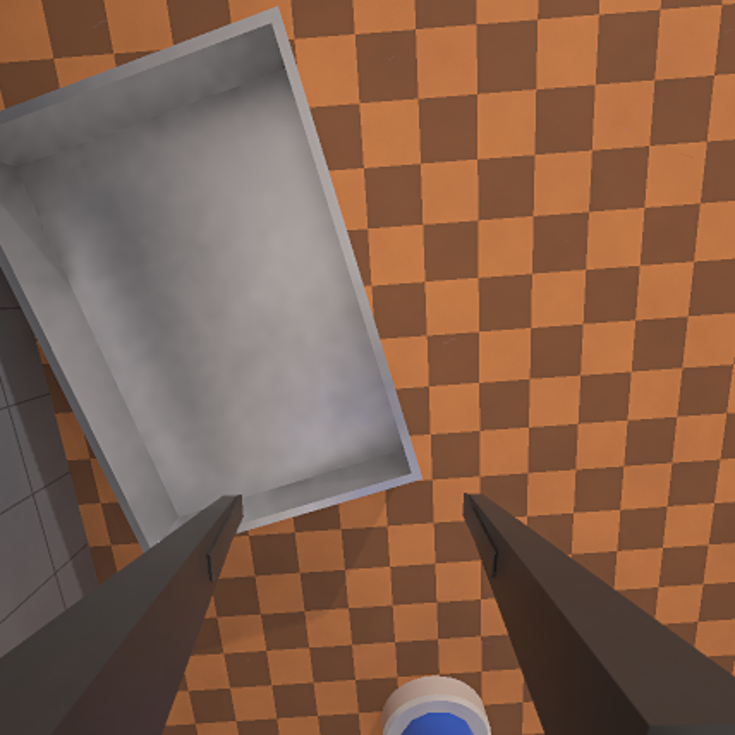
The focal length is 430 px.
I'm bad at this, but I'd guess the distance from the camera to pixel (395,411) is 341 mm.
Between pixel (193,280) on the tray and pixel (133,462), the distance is 127 mm.
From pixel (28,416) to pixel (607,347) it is 388 mm.
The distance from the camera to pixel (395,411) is 256 mm.
